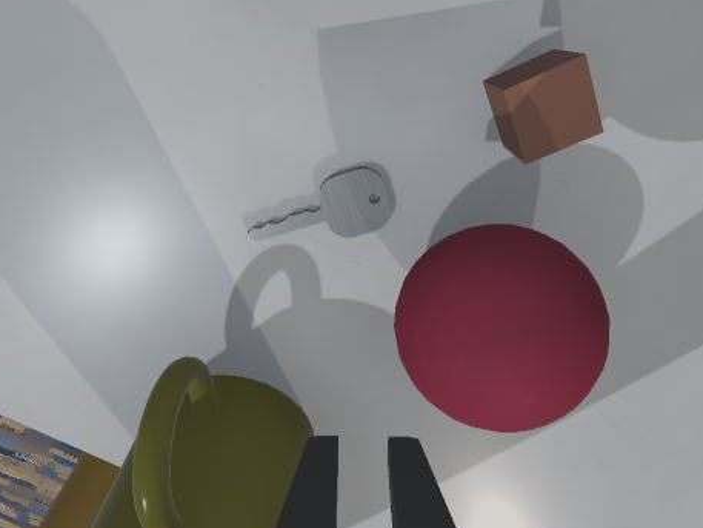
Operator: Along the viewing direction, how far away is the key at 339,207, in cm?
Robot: 17.9 cm
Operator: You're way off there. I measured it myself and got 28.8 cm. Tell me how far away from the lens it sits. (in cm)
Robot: 28.8 cm
